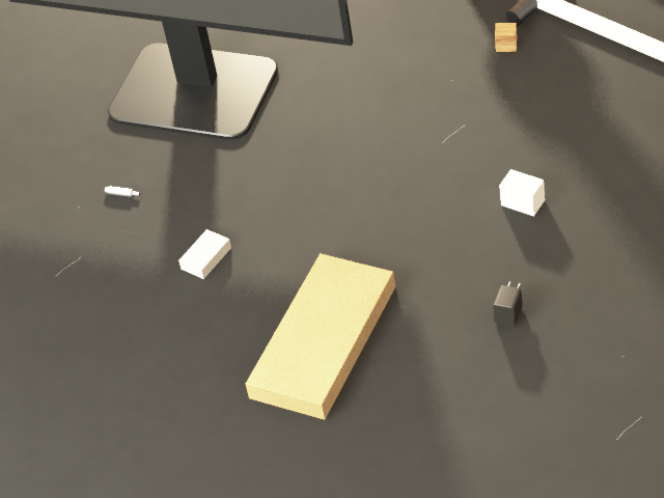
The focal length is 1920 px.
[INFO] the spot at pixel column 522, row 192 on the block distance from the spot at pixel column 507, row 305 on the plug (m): 0.2
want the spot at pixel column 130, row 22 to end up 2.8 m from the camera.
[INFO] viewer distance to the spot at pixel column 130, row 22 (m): 2.95
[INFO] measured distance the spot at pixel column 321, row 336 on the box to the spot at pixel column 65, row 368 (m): 0.34
